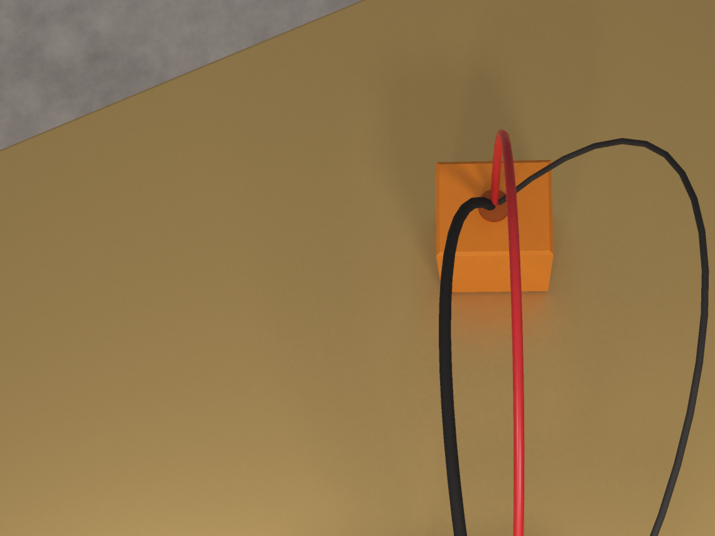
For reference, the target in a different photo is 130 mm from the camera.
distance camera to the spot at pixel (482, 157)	947 mm
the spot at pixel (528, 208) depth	838 mm
